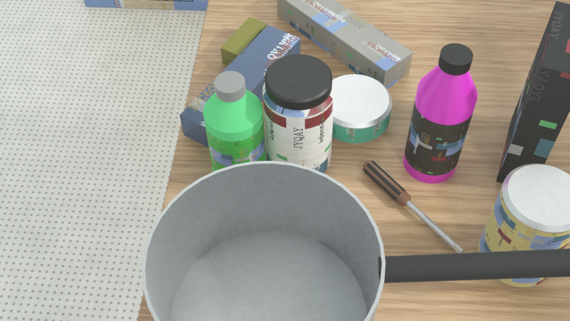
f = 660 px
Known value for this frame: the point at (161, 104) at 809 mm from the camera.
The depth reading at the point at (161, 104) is 809 mm.
